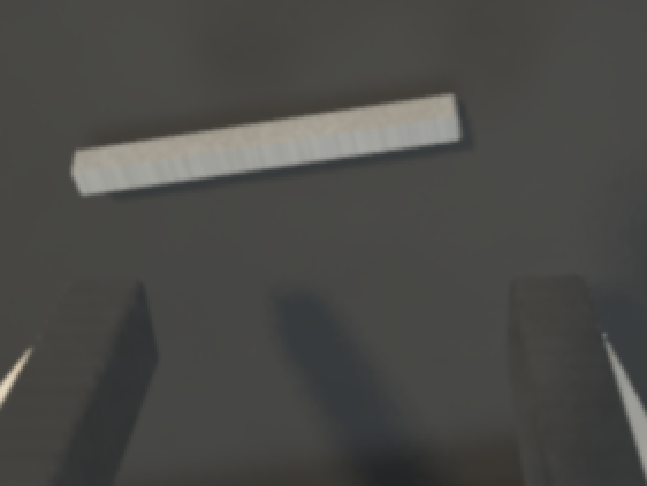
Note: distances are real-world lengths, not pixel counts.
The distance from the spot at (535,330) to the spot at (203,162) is 65 mm.
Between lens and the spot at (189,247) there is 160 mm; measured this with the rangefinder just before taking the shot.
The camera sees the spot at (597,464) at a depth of 80 mm.
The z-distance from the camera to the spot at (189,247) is 160 mm.
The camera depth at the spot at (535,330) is 96 mm.
